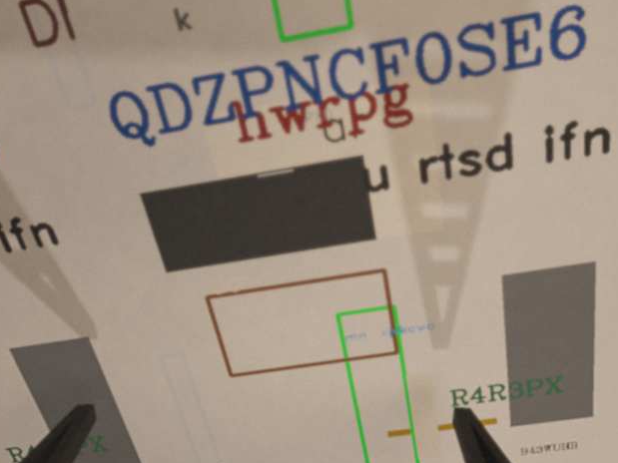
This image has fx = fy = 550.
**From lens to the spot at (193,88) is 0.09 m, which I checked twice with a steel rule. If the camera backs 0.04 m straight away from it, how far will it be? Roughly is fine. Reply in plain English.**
Going by the figure you gave, it's 0.13 m.

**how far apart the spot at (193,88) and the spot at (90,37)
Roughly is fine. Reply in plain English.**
0.02 m

